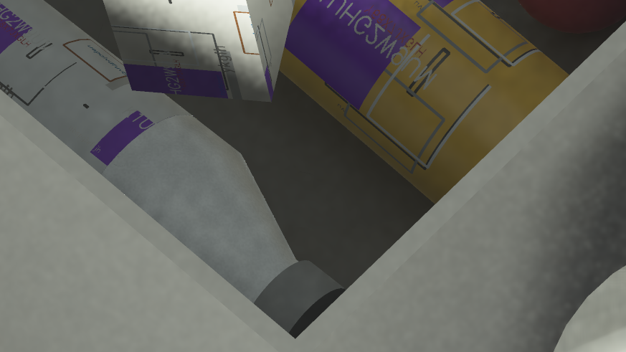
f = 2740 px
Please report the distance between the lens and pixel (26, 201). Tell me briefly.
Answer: The distance between the lens and pixel (26, 201) is 60.7 cm.
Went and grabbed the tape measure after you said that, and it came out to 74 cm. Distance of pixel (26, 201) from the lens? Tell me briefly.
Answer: The camera sees pixel (26, 201) at a depth of 74 cm.
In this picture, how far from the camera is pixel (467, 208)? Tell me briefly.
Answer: Pixel (467, 208) has a depth from the camera of 70.3 cm.
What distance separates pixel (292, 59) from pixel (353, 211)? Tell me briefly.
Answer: From pixel (292, 59) to pixel (353, 211) it is 6.6 cm.
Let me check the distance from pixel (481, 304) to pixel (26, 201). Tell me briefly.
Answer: A string stretched from pixel (481, 304) to pixel (26, 201) would measure 13.3 cm.
